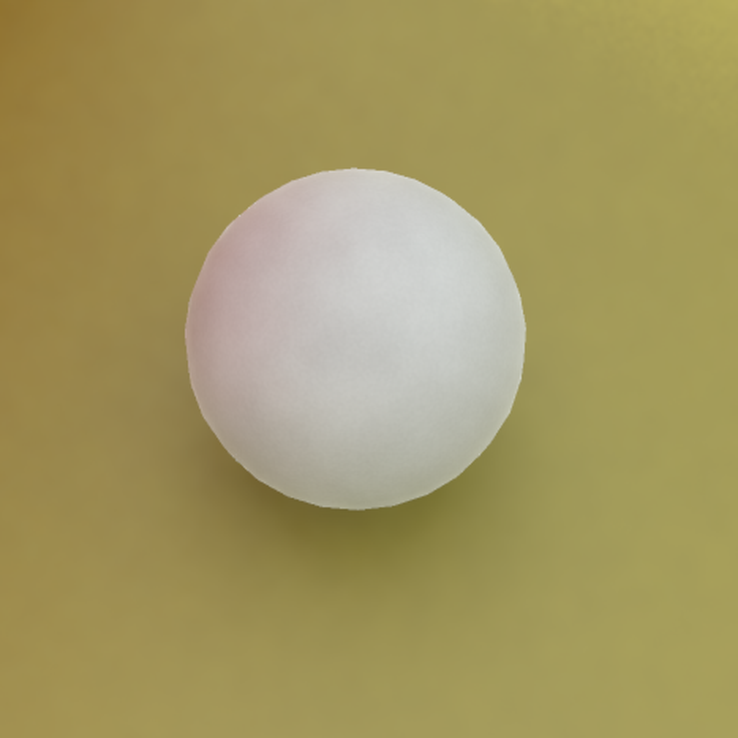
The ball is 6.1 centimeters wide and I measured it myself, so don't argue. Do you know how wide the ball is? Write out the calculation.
Physical size ≈ 6.1 cm (as stated)
No estimate is needed, so the answer is 6.1 cm.
